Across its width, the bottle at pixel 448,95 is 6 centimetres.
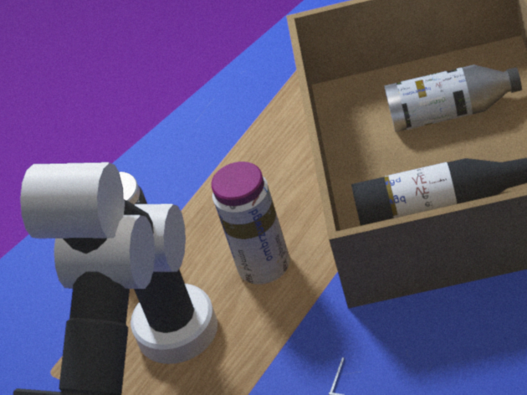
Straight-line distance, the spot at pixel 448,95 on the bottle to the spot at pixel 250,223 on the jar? About 33 centimetres.
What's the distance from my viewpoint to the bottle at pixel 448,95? About 196 centimetres.
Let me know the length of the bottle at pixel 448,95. About 17 centimetres.
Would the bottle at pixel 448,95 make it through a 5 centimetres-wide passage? No.
